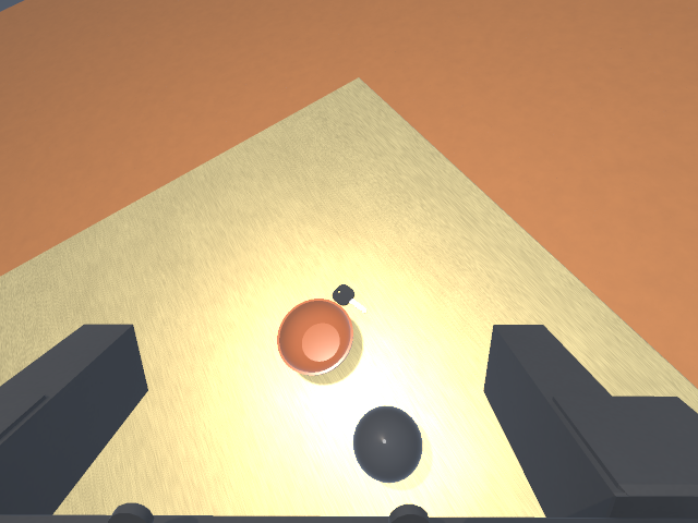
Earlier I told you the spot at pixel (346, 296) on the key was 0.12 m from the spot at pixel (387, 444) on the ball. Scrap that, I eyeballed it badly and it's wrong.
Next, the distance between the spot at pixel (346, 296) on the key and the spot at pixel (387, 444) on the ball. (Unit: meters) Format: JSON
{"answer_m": 0.199}
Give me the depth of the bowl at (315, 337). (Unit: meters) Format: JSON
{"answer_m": 0.476}
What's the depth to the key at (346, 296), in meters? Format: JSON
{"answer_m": 0.496}
